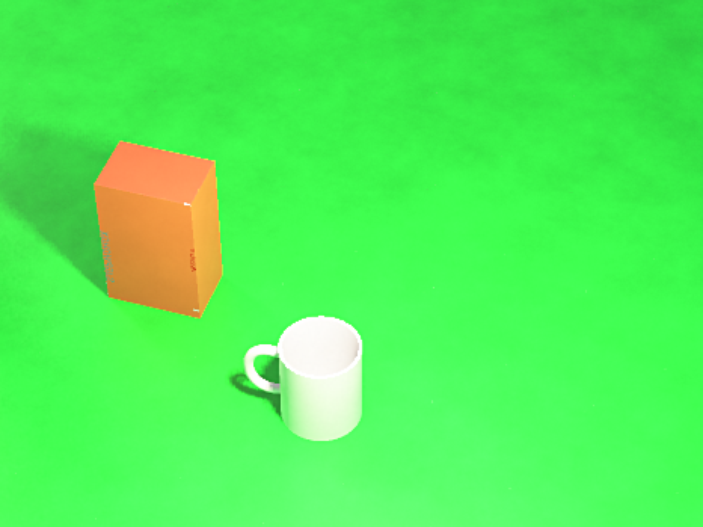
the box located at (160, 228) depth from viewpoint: 1.93 metres.
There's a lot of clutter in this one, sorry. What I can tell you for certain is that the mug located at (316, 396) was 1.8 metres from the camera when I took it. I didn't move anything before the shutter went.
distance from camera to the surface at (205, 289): 1.95 metres.
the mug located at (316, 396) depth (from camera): 1.8 metres.
